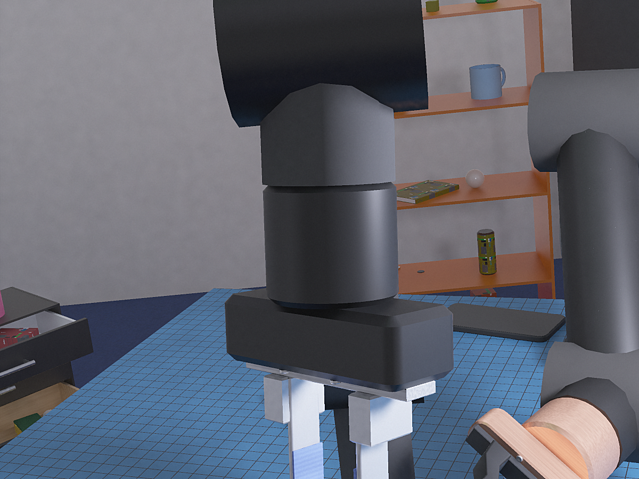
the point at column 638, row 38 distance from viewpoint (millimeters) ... 3110
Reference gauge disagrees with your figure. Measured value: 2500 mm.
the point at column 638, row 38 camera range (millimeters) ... 2500
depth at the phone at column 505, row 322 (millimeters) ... 1071
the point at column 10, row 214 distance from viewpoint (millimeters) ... 3353
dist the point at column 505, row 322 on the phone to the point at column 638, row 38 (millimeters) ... 1635
